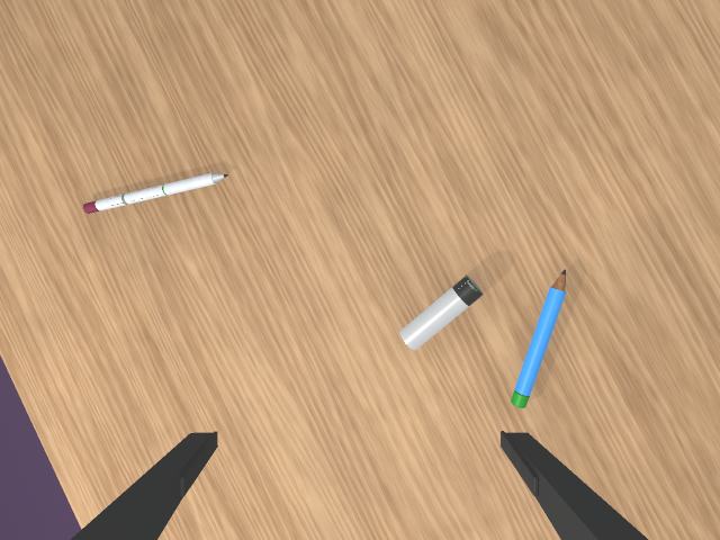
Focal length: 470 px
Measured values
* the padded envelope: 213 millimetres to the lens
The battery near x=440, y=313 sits 336 millimetres from the camera.
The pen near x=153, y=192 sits 399 millimetres from the camera.
